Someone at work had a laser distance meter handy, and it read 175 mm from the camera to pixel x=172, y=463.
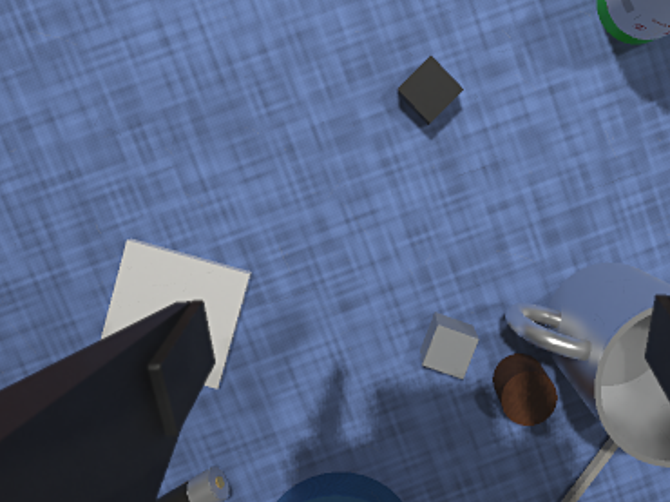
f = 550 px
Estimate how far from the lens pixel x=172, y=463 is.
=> 175 mm
